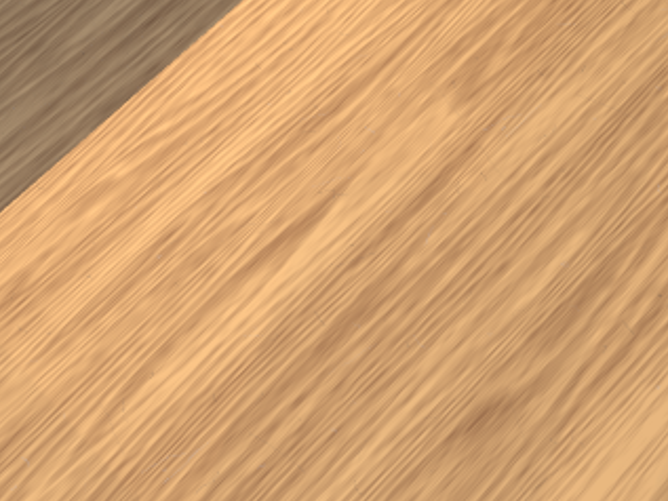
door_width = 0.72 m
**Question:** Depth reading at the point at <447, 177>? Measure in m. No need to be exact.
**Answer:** Somewhere near 0.47 m.

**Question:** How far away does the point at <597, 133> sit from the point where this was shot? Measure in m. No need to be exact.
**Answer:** Its depth is about 0.47 m.

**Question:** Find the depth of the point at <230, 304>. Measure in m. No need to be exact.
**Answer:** Estimated at 0.45 m.

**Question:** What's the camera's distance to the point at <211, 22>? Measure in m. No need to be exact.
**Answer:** Depth: 1.52 m.

